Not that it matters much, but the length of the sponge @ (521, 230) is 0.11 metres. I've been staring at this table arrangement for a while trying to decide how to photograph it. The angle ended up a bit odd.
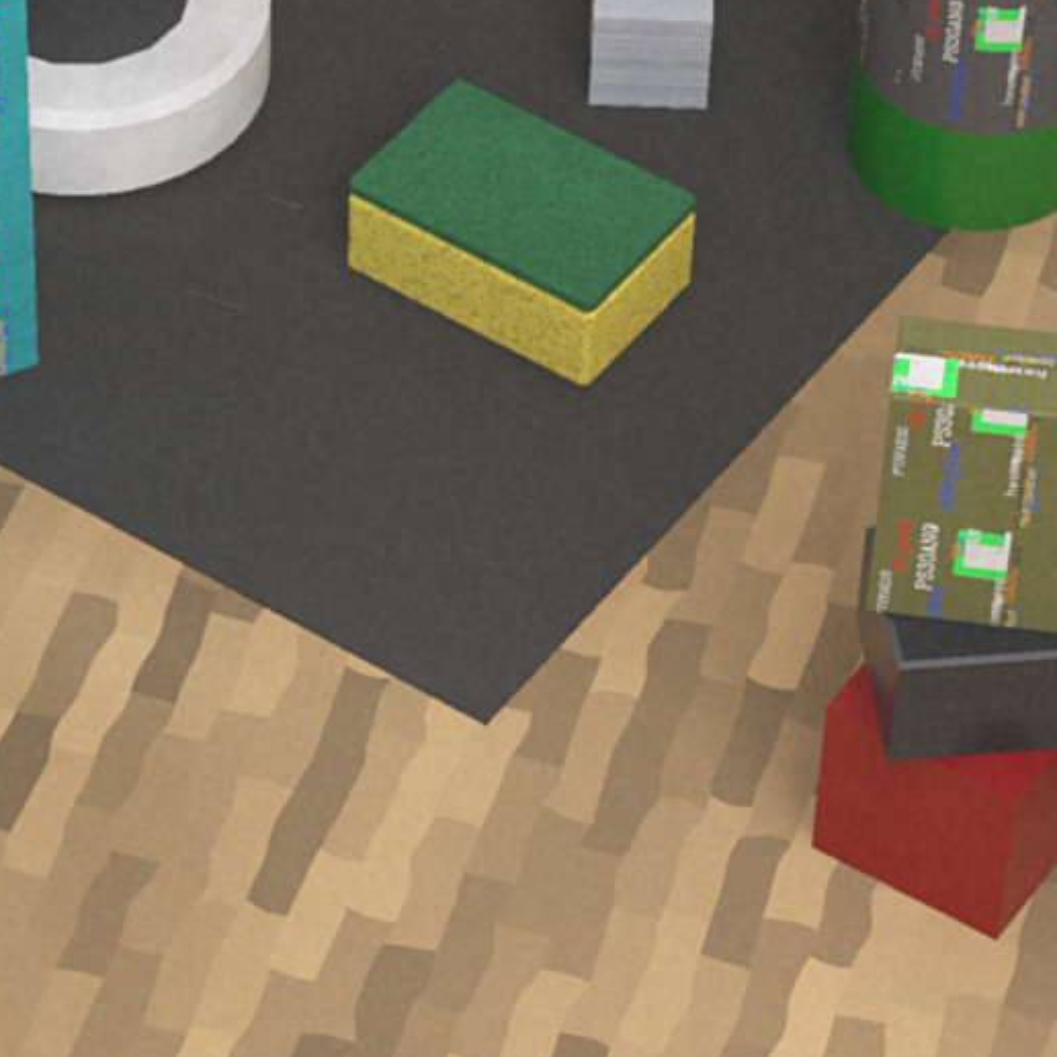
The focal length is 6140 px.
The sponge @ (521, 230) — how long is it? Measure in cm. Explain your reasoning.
Actual size ~ 11.0 cm (given)
There's nothing to calculate: the length is 11.0 cm.
